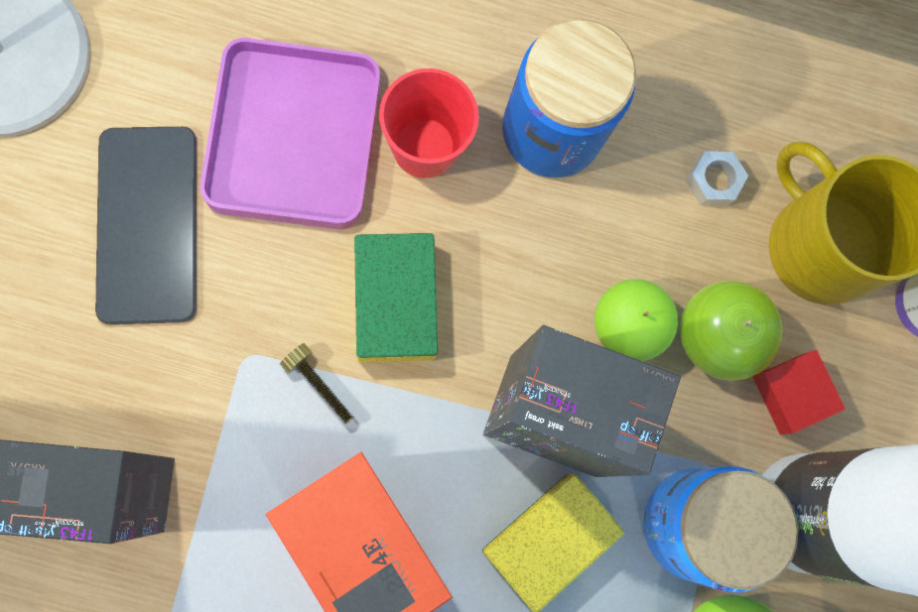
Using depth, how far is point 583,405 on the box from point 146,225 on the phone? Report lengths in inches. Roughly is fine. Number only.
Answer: 15
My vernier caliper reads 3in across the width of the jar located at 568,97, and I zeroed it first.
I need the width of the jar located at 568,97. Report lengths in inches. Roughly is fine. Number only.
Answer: 3
